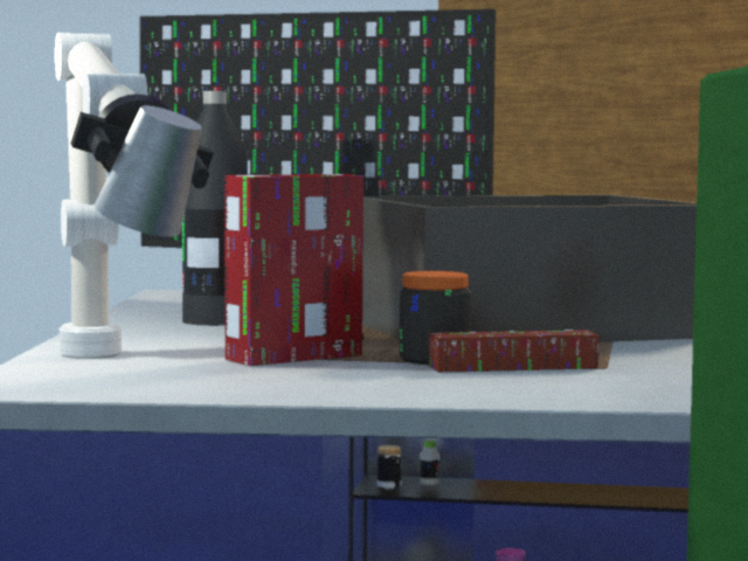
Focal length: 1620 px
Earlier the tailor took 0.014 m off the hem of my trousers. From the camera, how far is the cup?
1.4 m

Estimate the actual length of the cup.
0.11 m

